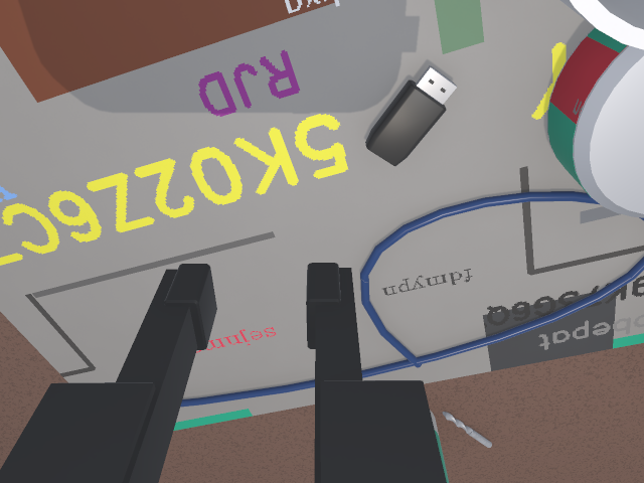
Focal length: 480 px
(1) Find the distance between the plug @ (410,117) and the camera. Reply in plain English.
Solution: 0.196 m from the camera.
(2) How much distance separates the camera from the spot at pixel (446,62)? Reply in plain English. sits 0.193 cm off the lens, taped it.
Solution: 0.193 cm can't be right. It looks like about 0.193 m.
